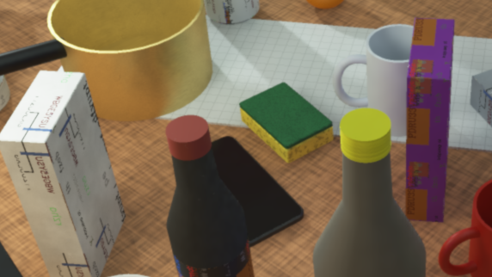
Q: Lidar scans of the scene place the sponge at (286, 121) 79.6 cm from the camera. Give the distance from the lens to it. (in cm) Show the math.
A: Depth = 79.6 cm (your figure)
Answer: 79.6 cm
